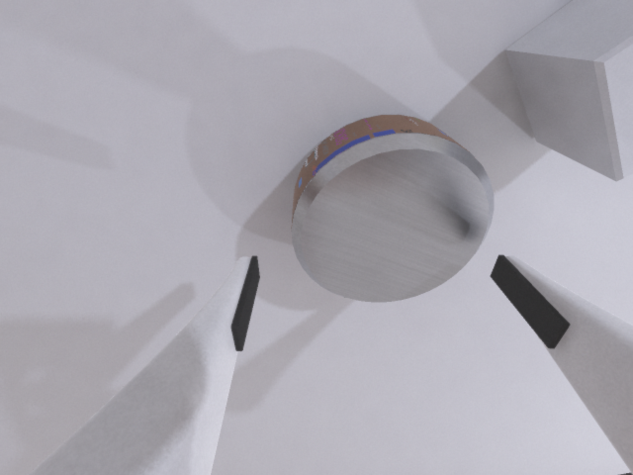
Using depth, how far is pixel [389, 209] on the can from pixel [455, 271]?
~4.9 cm
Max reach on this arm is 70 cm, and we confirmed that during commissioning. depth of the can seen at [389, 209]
~11.4 cm
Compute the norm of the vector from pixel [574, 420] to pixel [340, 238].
~39.1 cm
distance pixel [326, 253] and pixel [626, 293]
~22.3 cm
